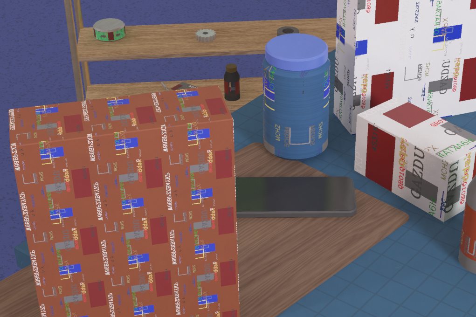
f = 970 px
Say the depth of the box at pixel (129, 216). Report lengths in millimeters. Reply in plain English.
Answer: The distance between the lens and the box at pixel (129, 216) is 781 mm.
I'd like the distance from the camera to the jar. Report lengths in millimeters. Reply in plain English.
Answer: The depth of the jar is 1058 mm.
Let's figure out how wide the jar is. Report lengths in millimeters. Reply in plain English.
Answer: The width across the jar works out to 73 mm.
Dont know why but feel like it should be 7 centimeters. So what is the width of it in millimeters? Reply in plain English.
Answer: Width-wise, the jar comes in at 73 mm.
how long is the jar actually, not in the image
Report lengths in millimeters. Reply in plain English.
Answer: The longest visible dimension of the jar is 142 mm.
